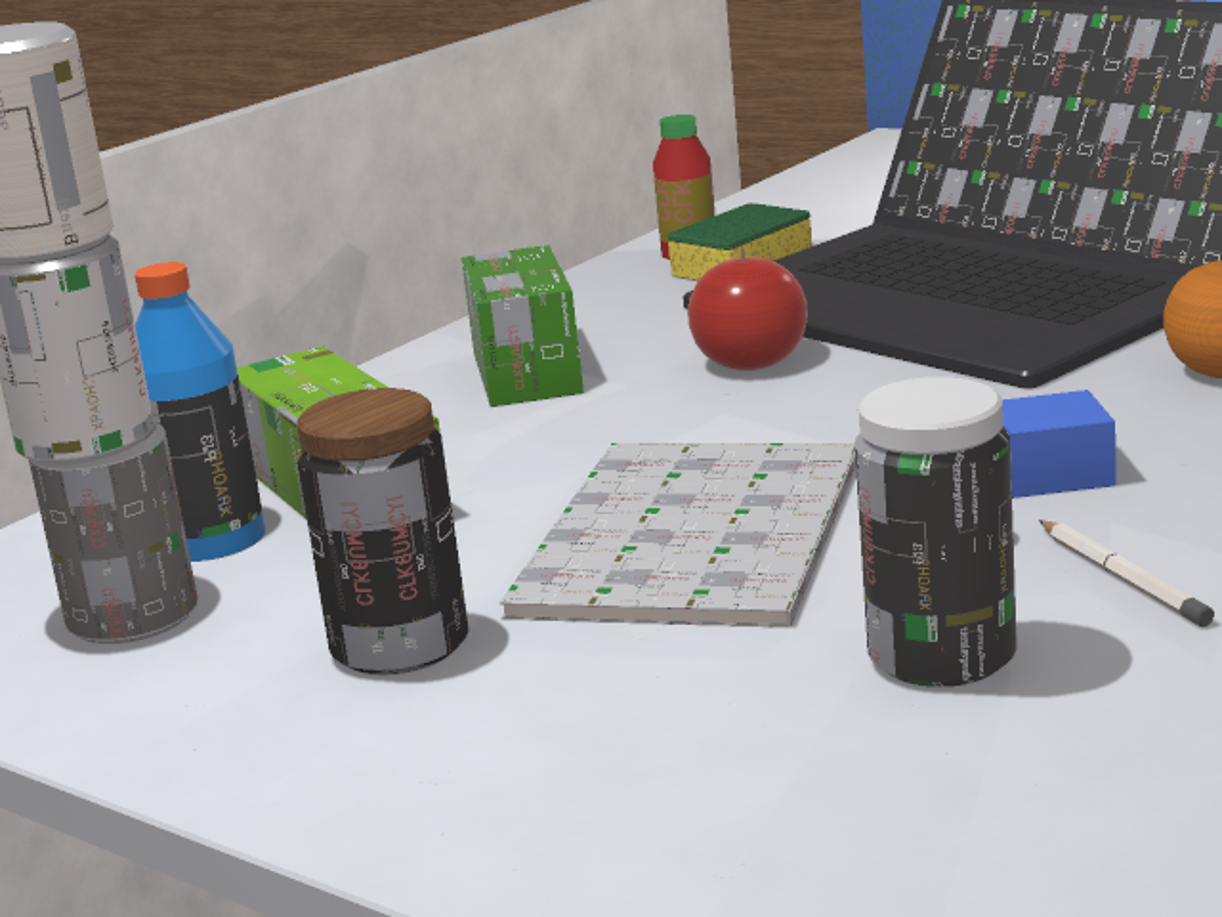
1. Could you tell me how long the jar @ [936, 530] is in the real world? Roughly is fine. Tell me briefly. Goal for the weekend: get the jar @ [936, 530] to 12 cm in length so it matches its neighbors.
15 cm.
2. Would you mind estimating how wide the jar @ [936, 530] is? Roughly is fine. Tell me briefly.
roughly 7 cm
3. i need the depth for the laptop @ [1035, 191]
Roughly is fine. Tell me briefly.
Close to 161 cm.
